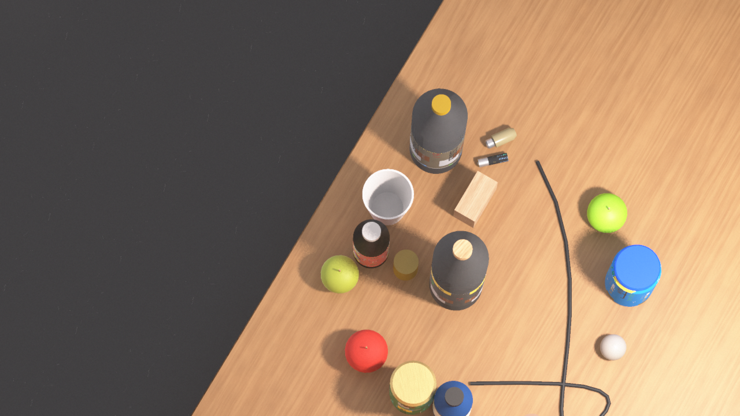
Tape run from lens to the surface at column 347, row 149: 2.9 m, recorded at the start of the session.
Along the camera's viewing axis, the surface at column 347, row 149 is 2.9 m out.
